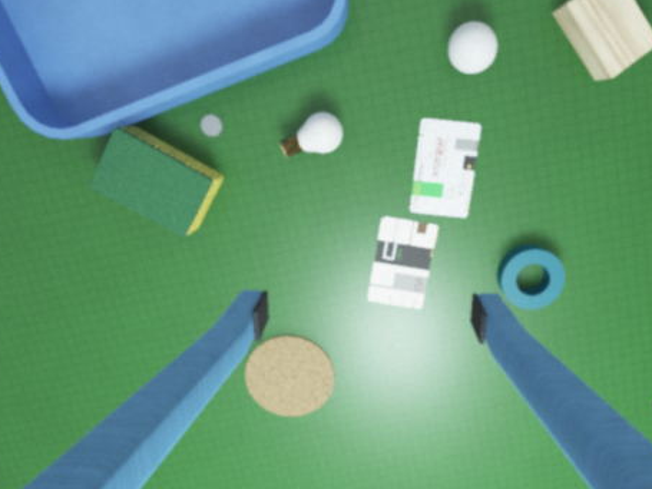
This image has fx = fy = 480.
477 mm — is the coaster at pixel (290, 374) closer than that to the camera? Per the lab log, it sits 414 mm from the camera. yes
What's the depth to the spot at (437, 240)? The camera depth at the spot at (437, 240) is 375 mm.
